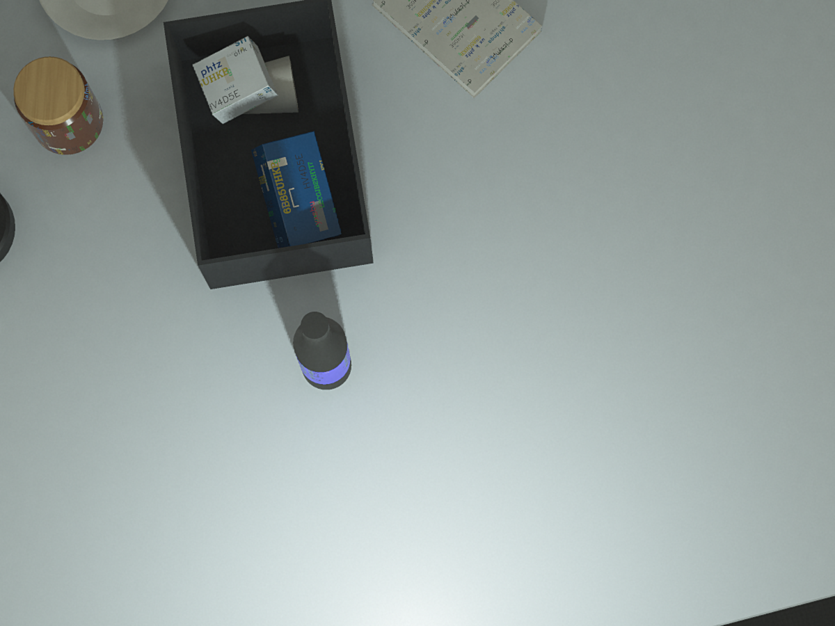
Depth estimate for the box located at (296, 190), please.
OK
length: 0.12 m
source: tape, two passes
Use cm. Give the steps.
Actual size: about 12.0 cm, as given
Endpoints: (282, 139), (310, 242)
Apparent size = sqrt((310 - 282)^2 + (242 - 139)^2) = 107 px
Focal length: about 1740 px
Distance = focal length * actual size / apparent size = 1740 * 12.0 / 107 = 195.1 cm
